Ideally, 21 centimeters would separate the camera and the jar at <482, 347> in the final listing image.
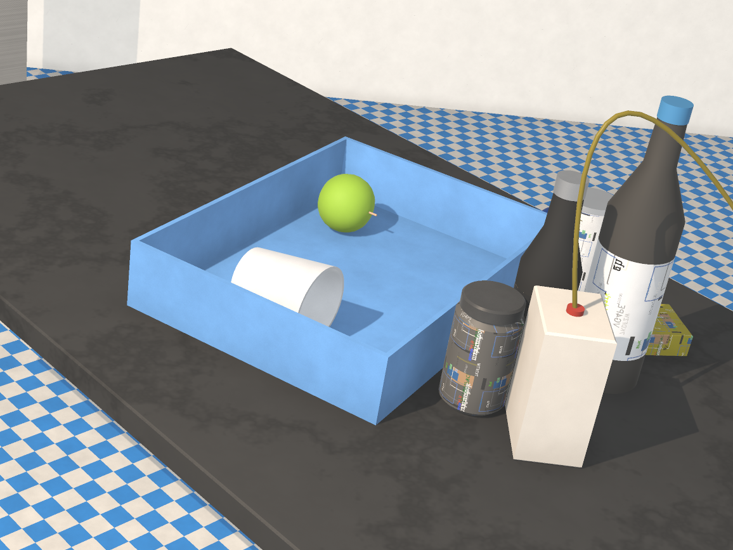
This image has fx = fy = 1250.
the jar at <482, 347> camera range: 115.1 centimeters
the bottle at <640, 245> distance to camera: 118.3 centimeters
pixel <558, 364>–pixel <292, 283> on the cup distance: 27.7 centimeters
